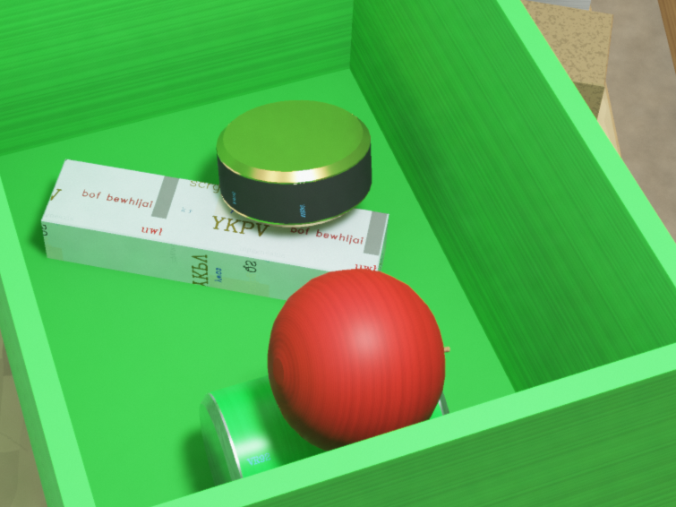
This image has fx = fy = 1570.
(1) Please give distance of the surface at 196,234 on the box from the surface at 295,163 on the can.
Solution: That's roughly 0.071 metres.
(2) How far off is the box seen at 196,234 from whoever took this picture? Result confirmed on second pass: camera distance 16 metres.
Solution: It looks closer to 0.857 metres, so I'd double-check that 16 metres.
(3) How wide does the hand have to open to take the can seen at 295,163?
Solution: It measures about 0.082 metres.
